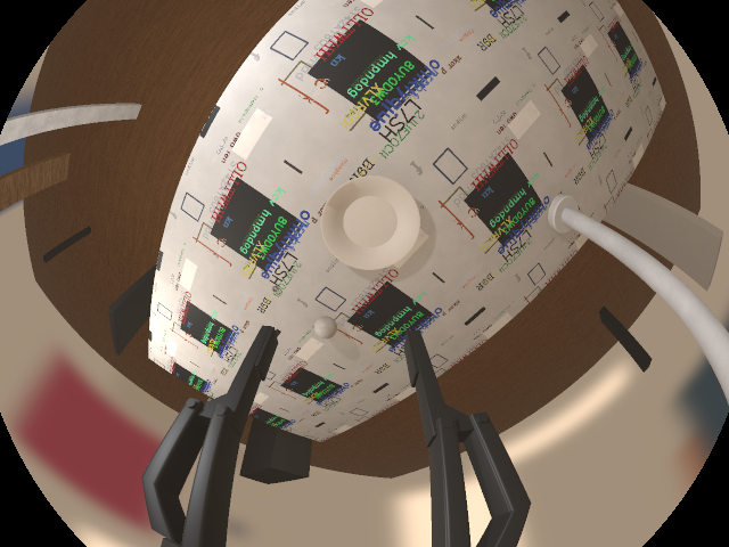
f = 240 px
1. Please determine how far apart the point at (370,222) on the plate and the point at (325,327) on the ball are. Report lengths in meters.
0.227 m.
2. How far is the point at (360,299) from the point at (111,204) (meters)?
2.226 m.
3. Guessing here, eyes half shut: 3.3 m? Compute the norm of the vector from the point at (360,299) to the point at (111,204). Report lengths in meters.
2.226 m.
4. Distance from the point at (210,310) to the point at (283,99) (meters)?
0.489 m.
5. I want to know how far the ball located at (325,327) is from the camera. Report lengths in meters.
0.479 m.
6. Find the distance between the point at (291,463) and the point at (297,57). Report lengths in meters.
1.572 m.
